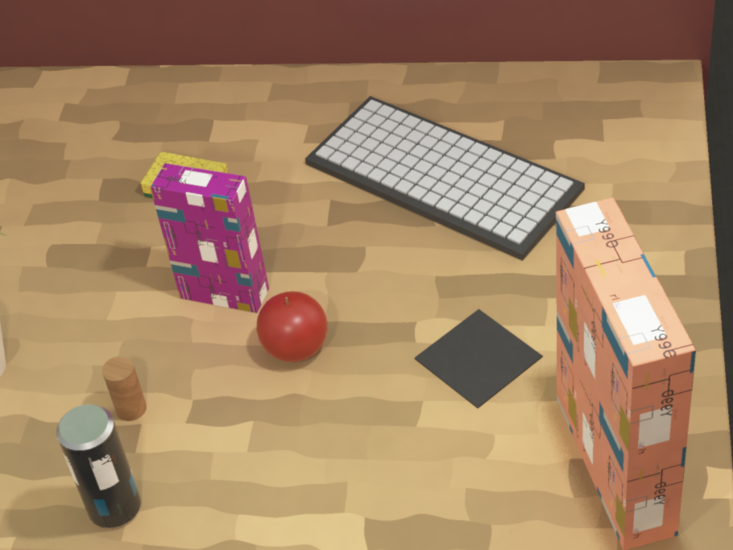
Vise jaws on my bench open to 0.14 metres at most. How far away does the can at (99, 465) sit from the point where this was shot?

1.39 metres

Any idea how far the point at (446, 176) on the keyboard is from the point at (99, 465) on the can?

0.56 metres

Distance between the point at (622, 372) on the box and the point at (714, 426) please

0.28 metres

